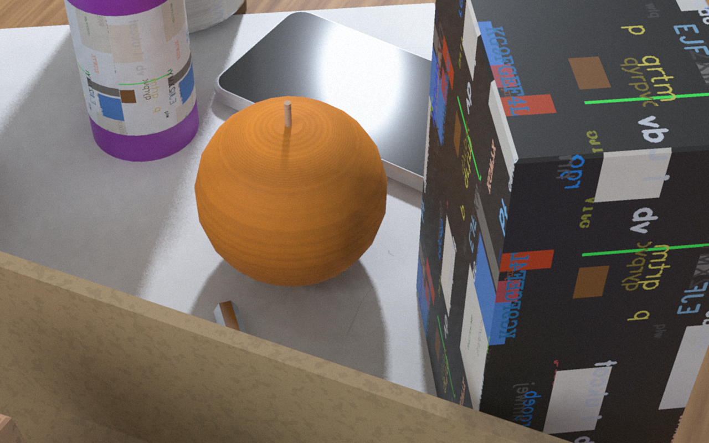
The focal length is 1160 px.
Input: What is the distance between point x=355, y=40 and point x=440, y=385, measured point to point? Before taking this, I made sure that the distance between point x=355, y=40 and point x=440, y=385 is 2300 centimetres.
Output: 2300 centimetres can't be right. It looks like about 19.7 centimetres.
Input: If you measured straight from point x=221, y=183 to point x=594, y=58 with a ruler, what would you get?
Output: About 16.4 centimetres.
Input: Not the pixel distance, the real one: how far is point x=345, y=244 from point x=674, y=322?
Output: About 13.7 centimetres.
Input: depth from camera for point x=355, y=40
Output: About 53.2 centimetres.
